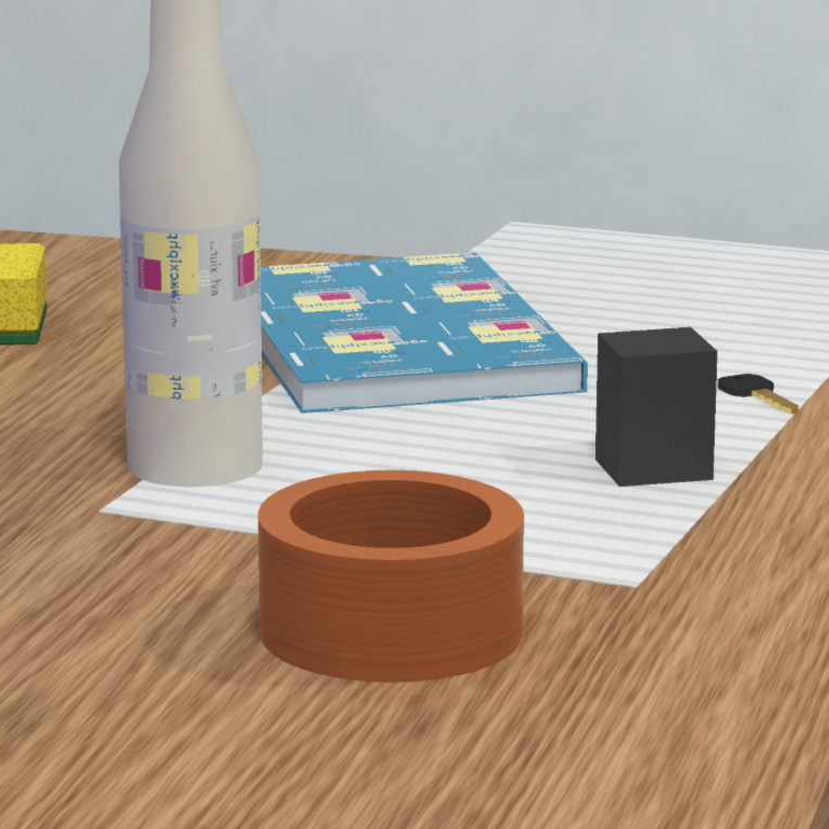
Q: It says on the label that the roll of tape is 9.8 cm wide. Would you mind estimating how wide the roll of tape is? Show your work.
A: Actual size = 9.8 cm, as given
There's nothing to calculate: the width is 9.8 cm.
